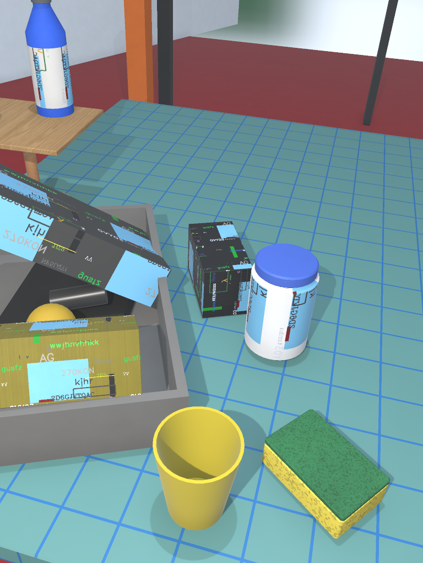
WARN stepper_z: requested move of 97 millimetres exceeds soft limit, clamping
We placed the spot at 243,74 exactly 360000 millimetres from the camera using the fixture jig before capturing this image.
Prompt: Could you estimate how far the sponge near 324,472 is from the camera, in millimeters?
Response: That's 512 millimetres.

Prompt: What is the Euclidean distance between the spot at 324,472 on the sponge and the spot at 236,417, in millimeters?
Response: Roughly 128 millimetres in a straight line.

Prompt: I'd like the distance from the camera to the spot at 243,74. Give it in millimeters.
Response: I think there's been a mix-up: it looks like 3825 millimetres, not 360000 millimetres.

